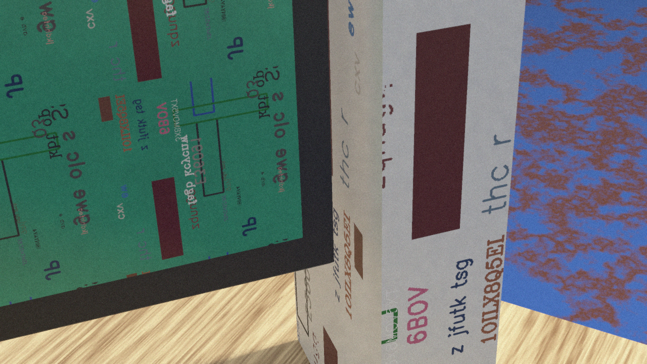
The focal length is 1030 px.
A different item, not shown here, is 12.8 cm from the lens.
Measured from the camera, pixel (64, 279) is 26 cm away.
